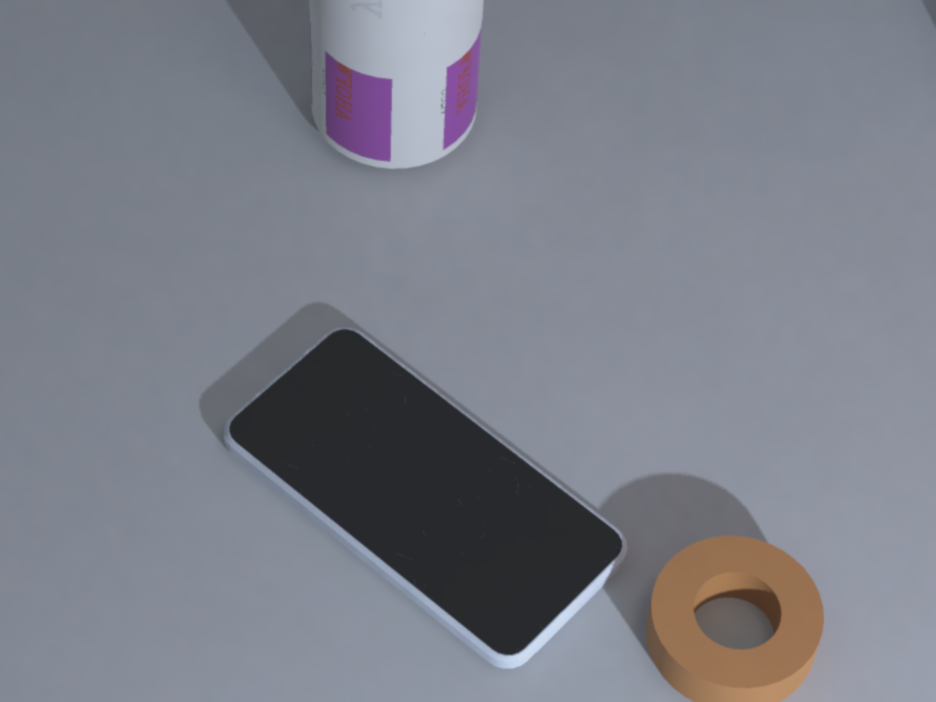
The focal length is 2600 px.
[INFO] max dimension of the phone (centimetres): 15
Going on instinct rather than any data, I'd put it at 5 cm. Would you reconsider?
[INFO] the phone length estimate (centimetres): 15
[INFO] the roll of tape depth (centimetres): 96
